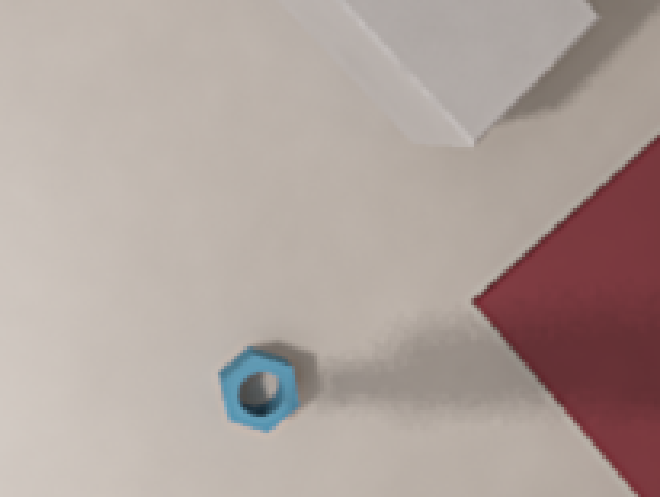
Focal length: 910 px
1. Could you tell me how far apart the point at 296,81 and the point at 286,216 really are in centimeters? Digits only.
3.5
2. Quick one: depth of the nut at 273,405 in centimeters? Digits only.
24.4
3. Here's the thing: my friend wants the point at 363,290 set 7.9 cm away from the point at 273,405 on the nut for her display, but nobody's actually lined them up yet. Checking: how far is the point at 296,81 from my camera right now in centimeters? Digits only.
24
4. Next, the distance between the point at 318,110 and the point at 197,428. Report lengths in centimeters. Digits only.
9.2
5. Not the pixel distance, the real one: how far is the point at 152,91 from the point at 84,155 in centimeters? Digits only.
2.4
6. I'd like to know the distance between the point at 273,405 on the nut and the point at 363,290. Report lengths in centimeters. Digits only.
4
